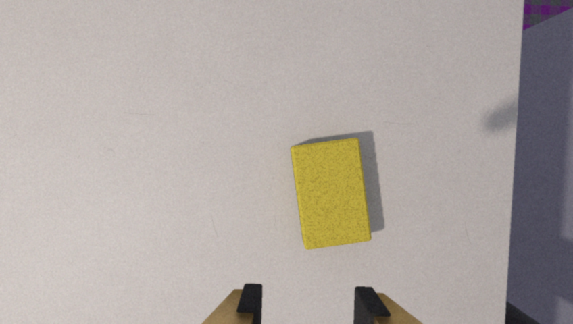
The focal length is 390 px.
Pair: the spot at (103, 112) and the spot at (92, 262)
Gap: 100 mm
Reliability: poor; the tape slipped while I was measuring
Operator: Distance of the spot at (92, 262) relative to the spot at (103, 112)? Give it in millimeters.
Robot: 139
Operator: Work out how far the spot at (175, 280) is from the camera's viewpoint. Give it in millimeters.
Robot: 361
